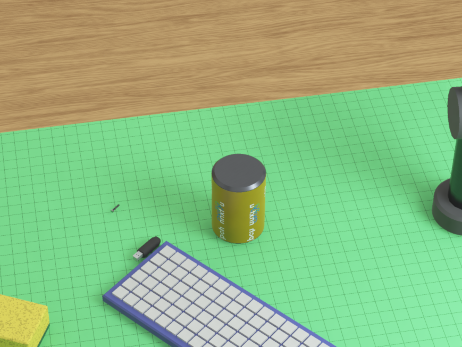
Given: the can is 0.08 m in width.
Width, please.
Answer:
0.08 m
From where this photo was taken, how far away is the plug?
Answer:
2.17 m
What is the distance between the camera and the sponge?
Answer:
2.03 m
